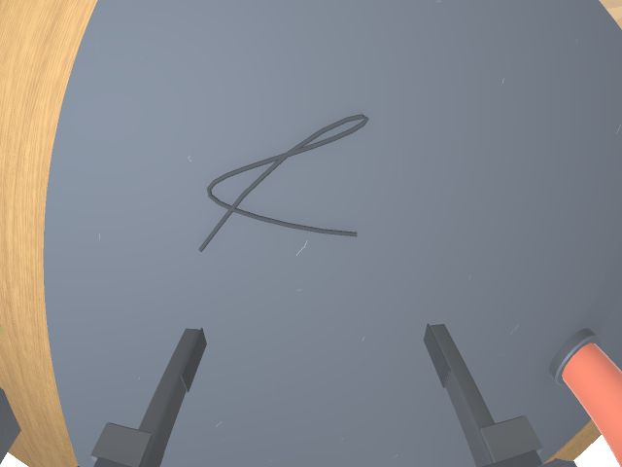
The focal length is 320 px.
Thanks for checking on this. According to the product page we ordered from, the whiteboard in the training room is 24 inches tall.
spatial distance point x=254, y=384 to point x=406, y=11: 14.1 inches.
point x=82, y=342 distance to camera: 10.8 inches.
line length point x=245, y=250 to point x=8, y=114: 53.8 inches.
